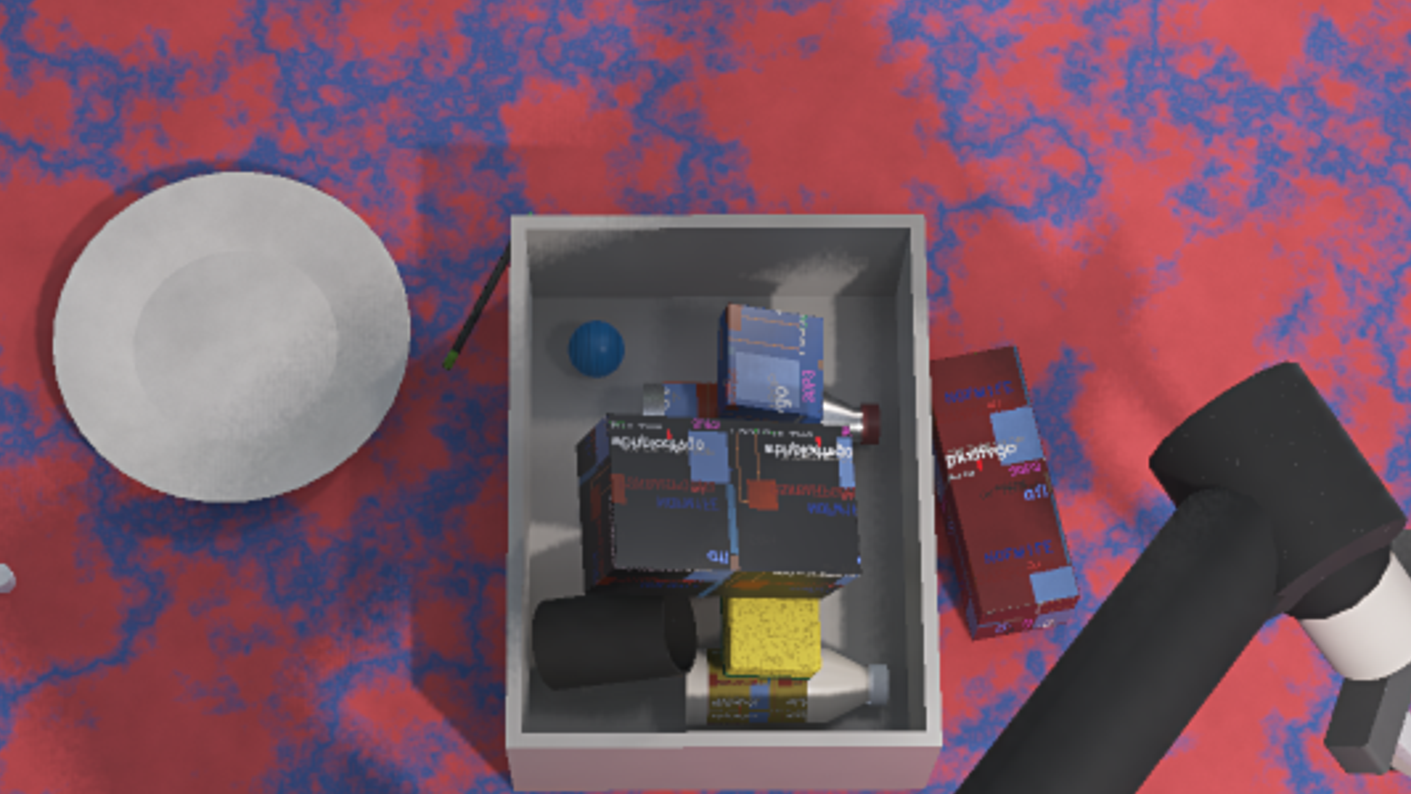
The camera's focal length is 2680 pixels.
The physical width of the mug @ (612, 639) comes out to 0.06 m.
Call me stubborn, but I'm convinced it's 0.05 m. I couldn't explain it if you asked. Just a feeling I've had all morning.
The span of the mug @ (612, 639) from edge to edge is 0.06 m.
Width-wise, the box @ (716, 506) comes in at 0.12 m.
